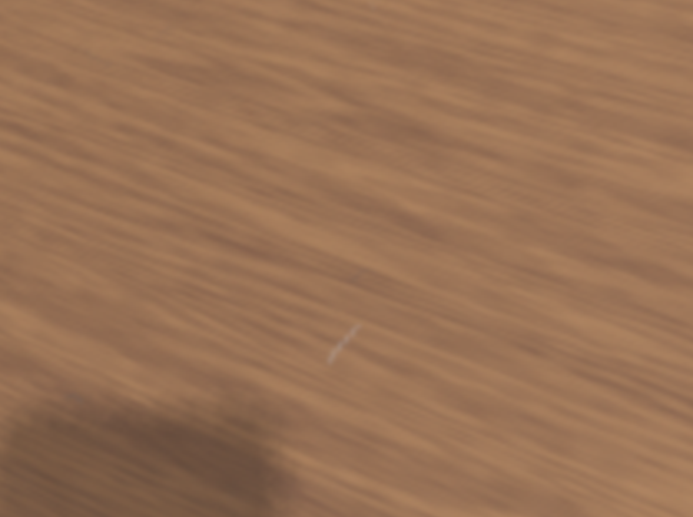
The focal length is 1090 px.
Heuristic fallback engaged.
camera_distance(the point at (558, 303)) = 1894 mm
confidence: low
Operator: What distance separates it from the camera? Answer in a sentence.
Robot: The camera is 229 mm from the point at (558, 303).
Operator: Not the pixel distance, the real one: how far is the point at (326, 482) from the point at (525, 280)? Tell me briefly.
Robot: Estimated: 58 mm.
